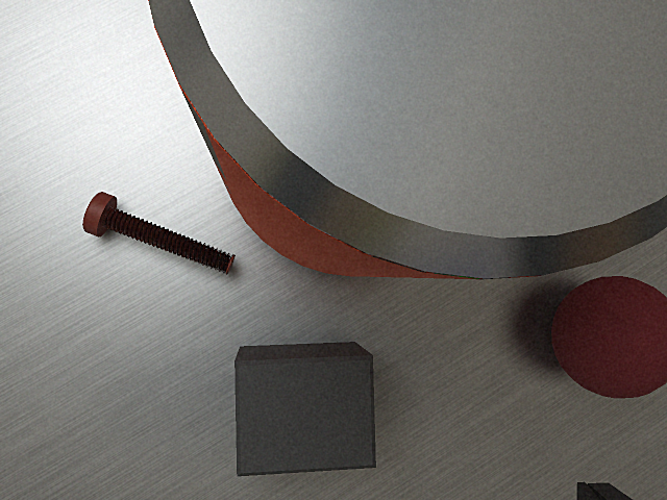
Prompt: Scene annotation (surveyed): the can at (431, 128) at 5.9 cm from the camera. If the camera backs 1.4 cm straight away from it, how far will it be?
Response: 7.3 cm.

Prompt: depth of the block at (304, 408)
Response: 13.7 cm.

